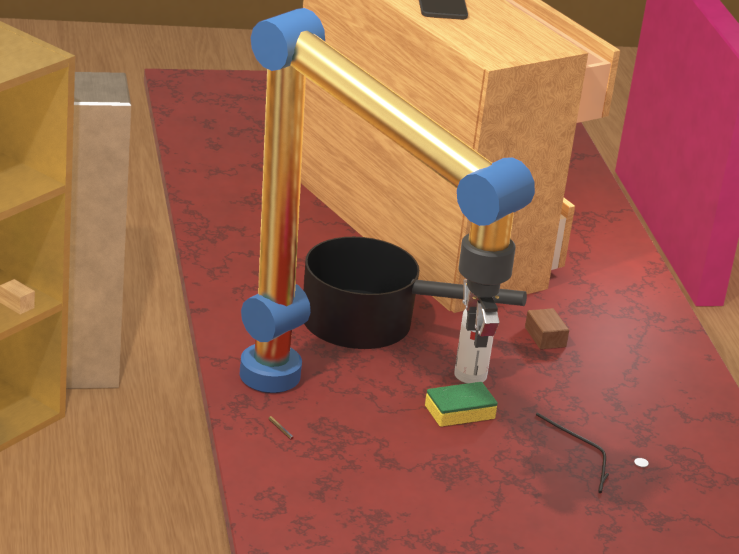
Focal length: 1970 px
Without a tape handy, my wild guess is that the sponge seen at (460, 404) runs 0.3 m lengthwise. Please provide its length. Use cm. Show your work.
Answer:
Distance ≈ 276.1 cm
Edge pixels: (427, 408), (494, 399)
Apparent size = √((494 − 427)² + (408 − 399)²) = 68 px
Physical size = distance × apparent size / focal length = 276.1 × 68 / 1970 = 9.5 cm
